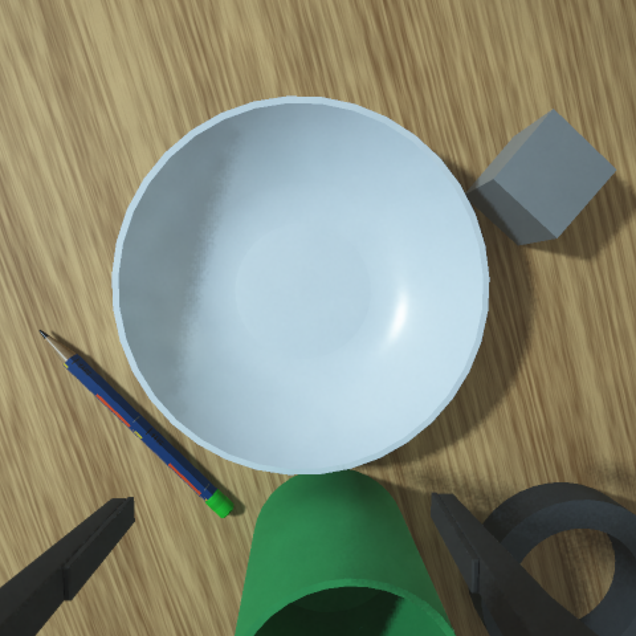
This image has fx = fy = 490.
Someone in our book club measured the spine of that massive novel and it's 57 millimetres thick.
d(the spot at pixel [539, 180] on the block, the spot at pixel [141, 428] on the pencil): 240 millimetres
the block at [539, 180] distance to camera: 231 millimetres
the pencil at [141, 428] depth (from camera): 265 millimetres
